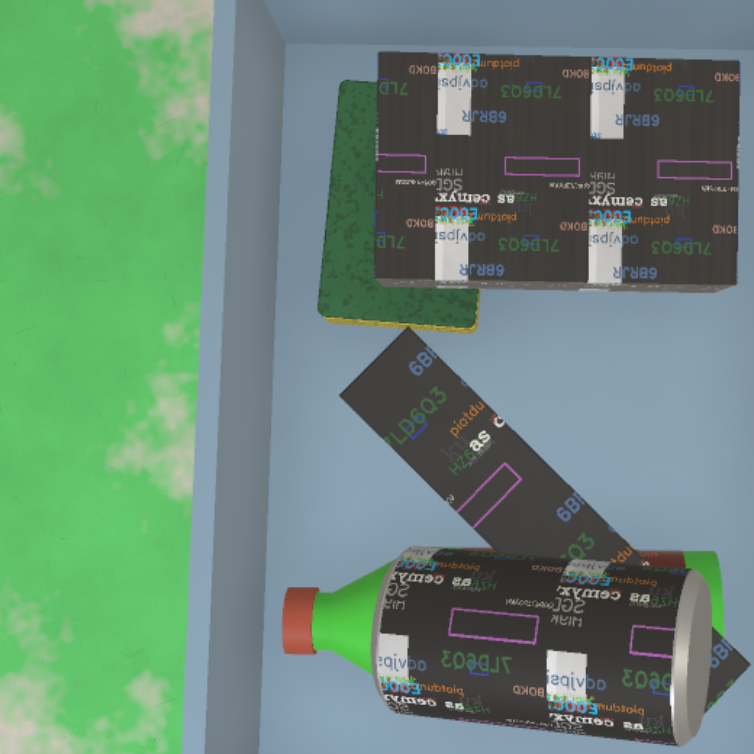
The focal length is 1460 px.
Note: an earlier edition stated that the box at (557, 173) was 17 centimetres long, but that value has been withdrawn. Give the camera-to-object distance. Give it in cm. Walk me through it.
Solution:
True size ≈ 15.6 cm
Edges: (375, 169), (736, 175)
Size in pixels = √((736 − 375)² + (175 − 169)²) = 361 px
Depth = focal length × true size / size in pixels = 1460 × 15.6 / 361 = 63.1 cm
